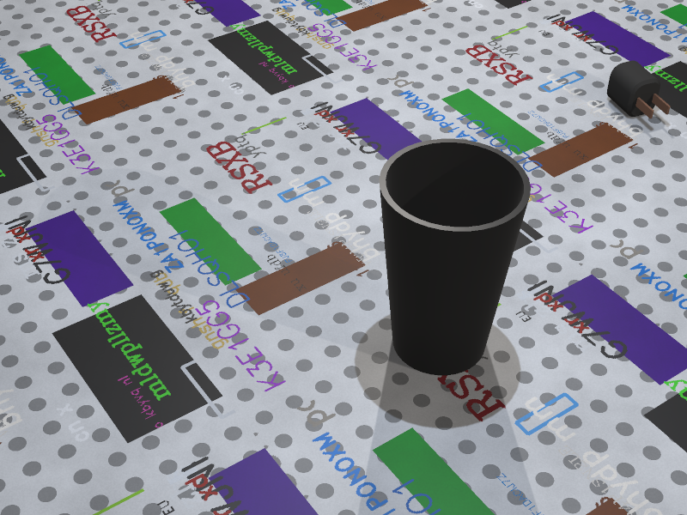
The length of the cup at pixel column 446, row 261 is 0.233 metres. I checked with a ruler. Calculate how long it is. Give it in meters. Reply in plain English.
The span of the cup at pixel column 446, row 261 along its longest direction is 0.233 metres.

